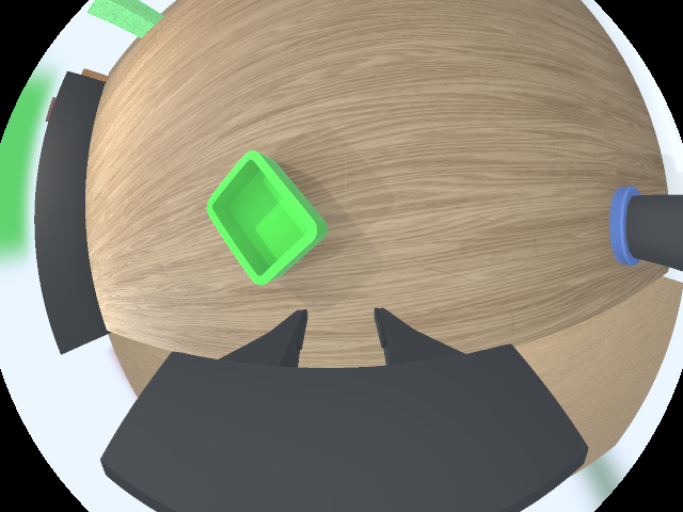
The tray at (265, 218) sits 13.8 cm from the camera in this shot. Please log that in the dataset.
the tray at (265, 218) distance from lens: 13.8 cm
